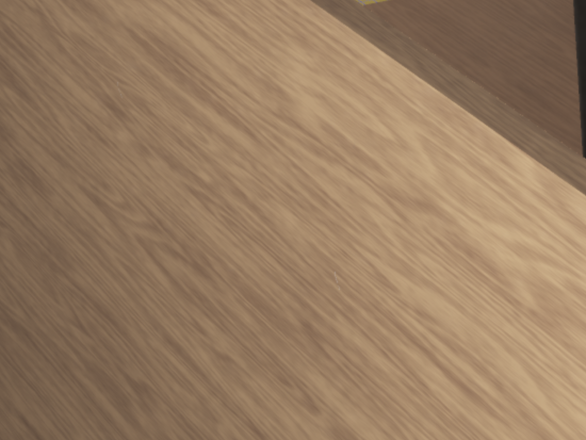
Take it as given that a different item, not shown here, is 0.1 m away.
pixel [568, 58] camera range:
2.9 m
